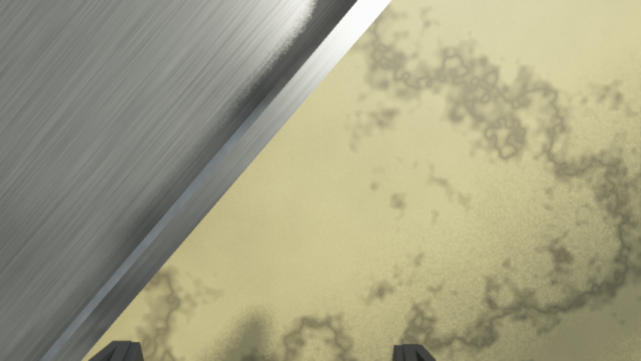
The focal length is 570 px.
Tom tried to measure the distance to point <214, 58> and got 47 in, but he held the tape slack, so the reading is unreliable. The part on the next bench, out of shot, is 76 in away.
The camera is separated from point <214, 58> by 7 in.
